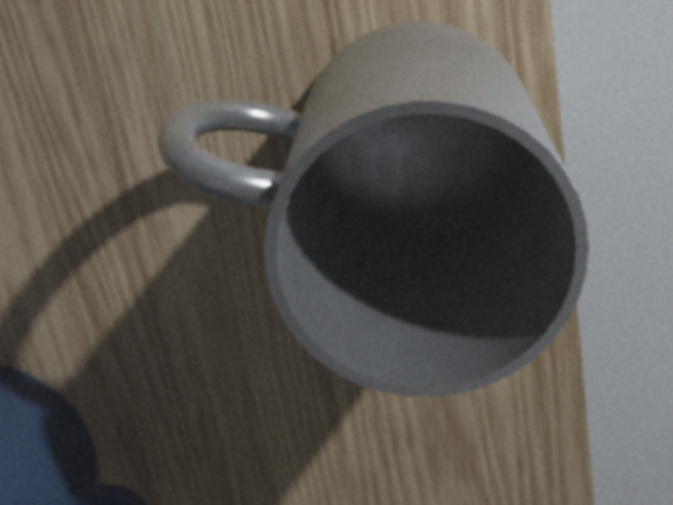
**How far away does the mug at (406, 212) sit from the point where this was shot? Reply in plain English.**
Maybe 0.333 m.

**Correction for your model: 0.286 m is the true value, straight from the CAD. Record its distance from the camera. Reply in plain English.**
Based on your figure, 0.286 m.

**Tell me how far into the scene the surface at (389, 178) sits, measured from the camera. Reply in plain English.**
0.282 m from the camera.

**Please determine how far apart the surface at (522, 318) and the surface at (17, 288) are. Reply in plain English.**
It comes to 0.169 m.

